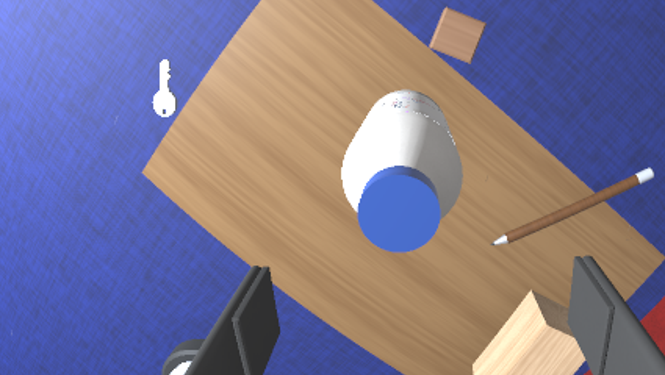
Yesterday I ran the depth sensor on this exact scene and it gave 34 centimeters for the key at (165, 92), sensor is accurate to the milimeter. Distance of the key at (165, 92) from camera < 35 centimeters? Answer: Yes.
